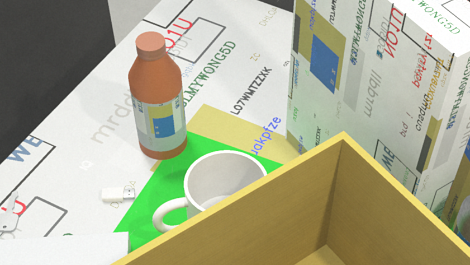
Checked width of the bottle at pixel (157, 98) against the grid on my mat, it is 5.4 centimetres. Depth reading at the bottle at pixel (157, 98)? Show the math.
Actual span = 5.4 cm, as given
Opposite edges: (131, 98), (182, 93)
Span in pixels = sqrt((182 - 131)**2 + (98 - 93)**2) = 51 px
Focal length ~ 740 px
Distance from the camera = focal length * actual span / span in pixels = 740 * 5.4 / 51 = 78.4 cm
